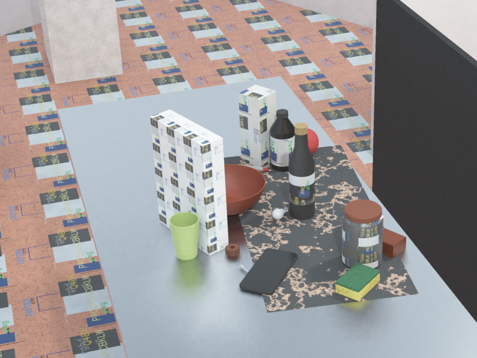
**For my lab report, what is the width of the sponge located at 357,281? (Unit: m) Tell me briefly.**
roughly 0.06 m

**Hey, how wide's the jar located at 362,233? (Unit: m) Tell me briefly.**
Around 0.08 m across.

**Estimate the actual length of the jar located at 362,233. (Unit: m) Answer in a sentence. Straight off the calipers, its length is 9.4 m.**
About 0.14 m, going by the photo. Is 9.4 m a typo?

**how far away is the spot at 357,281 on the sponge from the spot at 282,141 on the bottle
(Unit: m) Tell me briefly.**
Straight line: 0.56 m.

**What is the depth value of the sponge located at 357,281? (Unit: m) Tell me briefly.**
2.15 m.

